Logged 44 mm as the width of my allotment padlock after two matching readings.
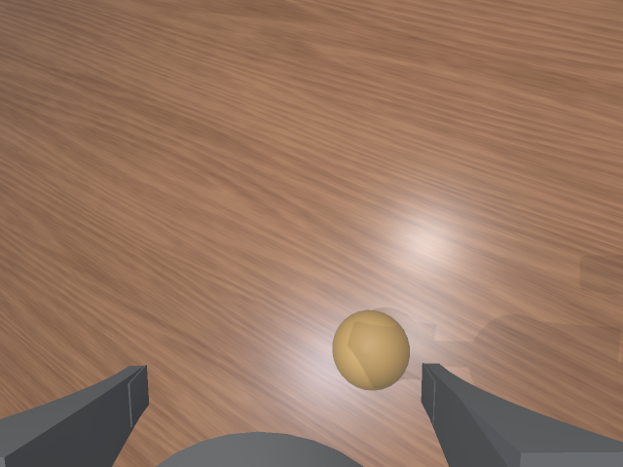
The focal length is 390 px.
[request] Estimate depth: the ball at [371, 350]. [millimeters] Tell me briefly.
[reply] The distance between the lens and the ball at [371, 350] is 306 mm.
